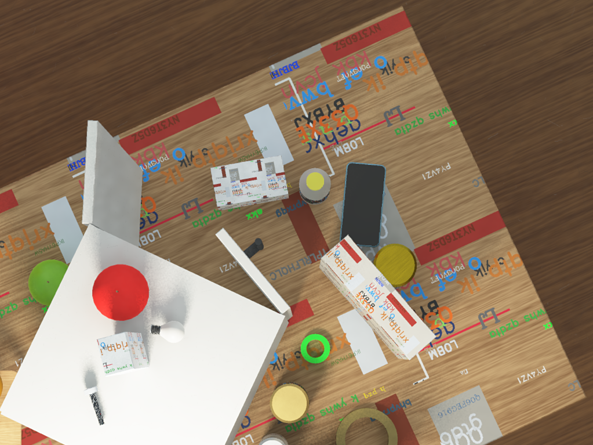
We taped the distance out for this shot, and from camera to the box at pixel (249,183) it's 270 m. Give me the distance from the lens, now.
It looks closer to 269 cm, so I'd double-check that 270 m.
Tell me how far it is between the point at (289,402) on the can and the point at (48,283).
46 cm
